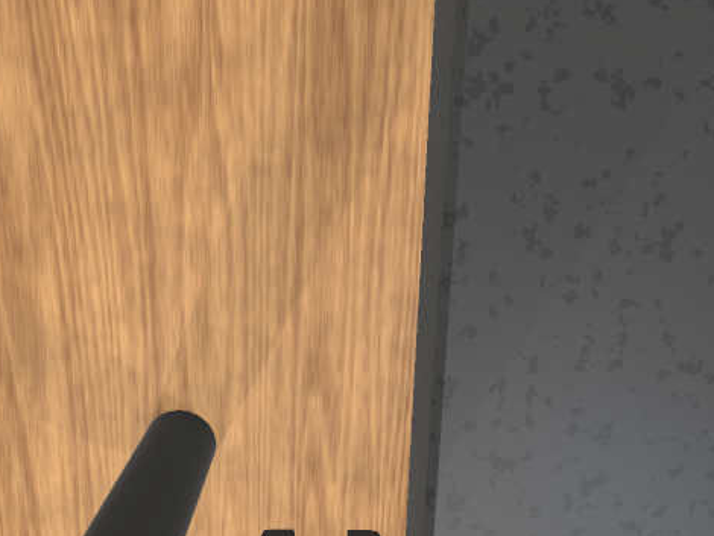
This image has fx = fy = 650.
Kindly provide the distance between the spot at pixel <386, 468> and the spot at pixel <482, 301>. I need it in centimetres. roughly 73.2 centimeters
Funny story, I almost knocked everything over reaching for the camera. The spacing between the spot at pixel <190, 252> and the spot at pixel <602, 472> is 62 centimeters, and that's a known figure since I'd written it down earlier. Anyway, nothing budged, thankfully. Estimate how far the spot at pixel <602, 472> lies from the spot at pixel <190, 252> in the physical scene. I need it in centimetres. 62 centimeters
